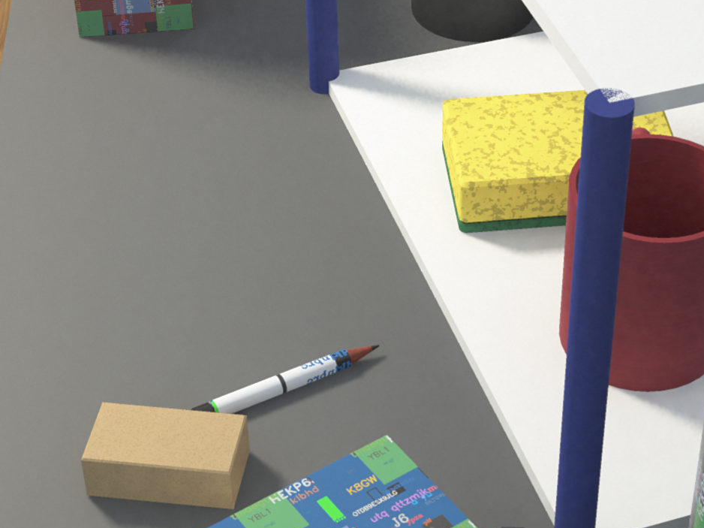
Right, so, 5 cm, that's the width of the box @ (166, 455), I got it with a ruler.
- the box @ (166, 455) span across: 5 cm.
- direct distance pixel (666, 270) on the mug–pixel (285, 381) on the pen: 22.6 cm.
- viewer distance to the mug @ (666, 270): 97 cm.
